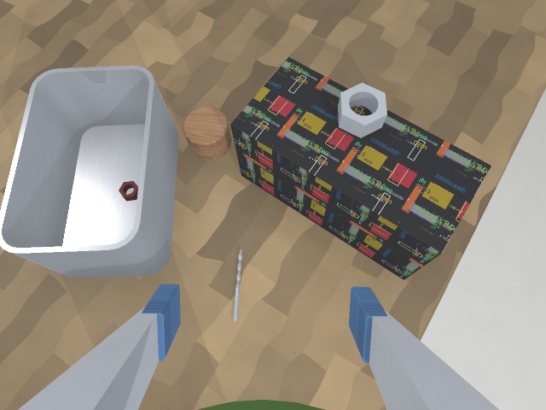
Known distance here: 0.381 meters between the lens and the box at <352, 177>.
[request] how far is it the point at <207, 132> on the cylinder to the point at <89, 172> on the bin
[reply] About 0.17 meters
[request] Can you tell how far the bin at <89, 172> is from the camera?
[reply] About 0.522 meters
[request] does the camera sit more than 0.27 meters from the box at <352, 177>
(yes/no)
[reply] Yes
